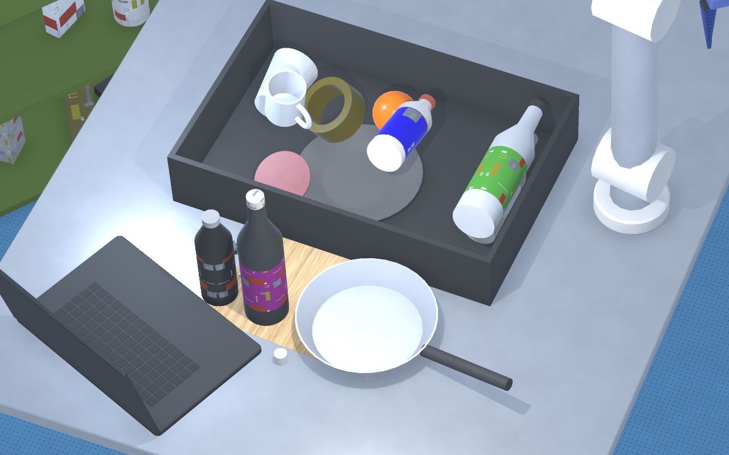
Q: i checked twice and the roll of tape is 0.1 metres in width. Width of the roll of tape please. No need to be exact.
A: 0.1 metres
